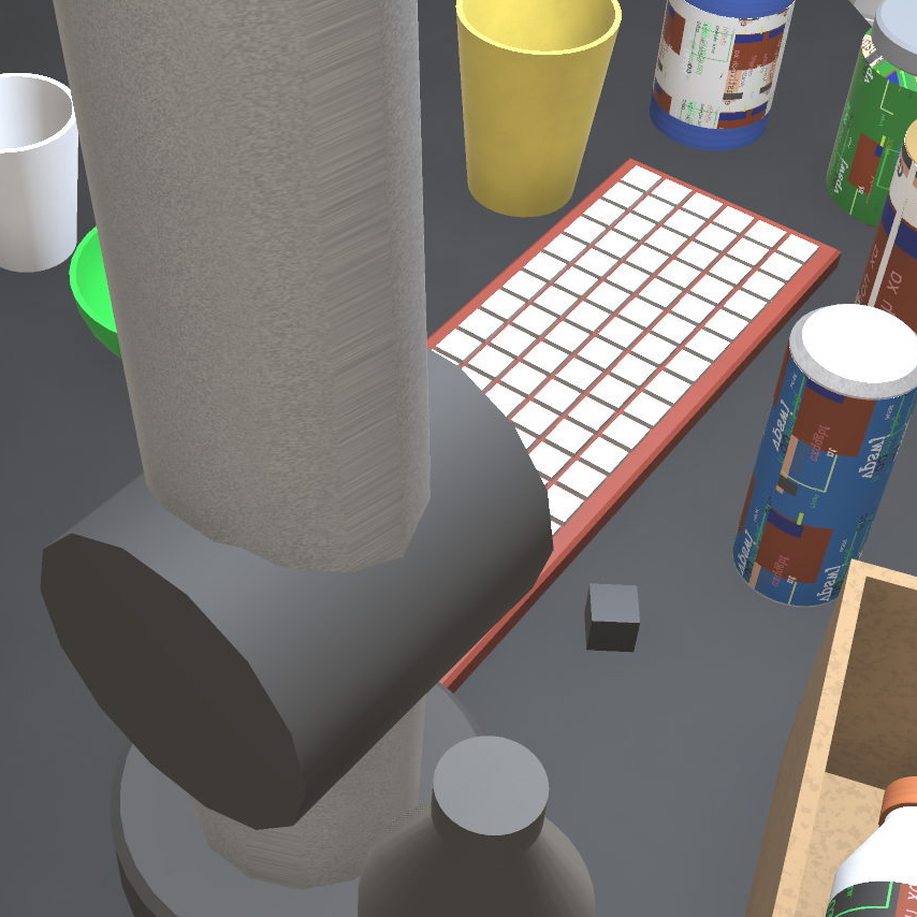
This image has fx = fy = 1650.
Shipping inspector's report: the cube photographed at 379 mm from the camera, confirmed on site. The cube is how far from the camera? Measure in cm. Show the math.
Depth = 37.9 cm (your figure)
There's nothing to calculate: the depth is 37.9 cm.
